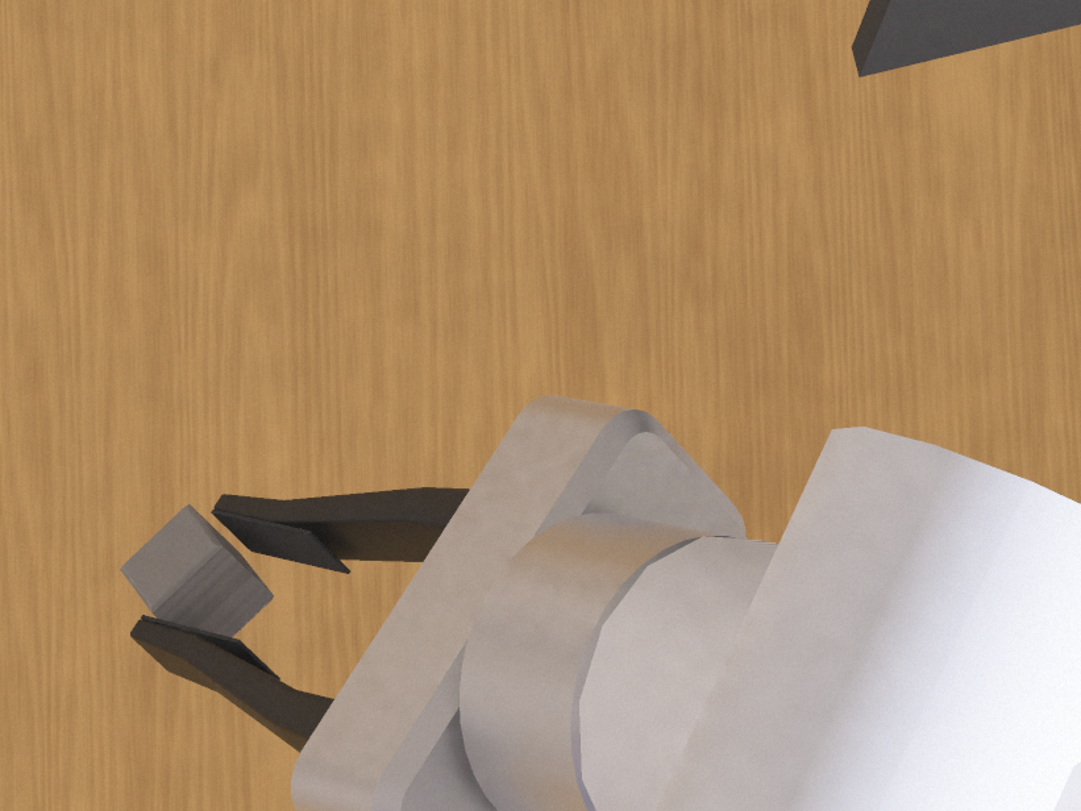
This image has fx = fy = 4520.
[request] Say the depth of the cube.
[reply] ~110 centimeters
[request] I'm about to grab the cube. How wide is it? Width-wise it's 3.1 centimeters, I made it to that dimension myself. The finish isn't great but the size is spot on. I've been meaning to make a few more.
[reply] 3.1 centimeters
